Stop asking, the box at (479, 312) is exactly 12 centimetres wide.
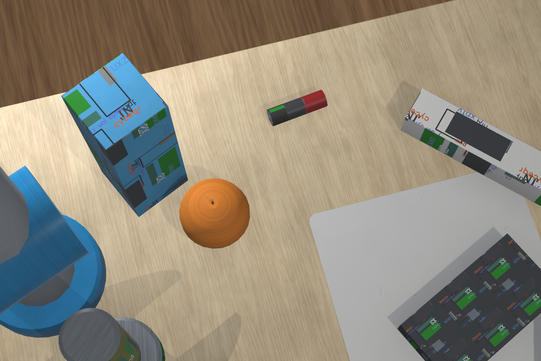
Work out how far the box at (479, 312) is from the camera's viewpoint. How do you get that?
Actual size = 12.0 cm (your figure)
Edge pixels: (452, 280), (507, 342)
Apparent size = sqrt((507 - 452)^2 + (342 - 280)^2) = 83 px
Focal length: about 850 px
Distance from the camera = focal length * actual size / apparent size = 850 * 12.0 / 83 = 122.9 cm
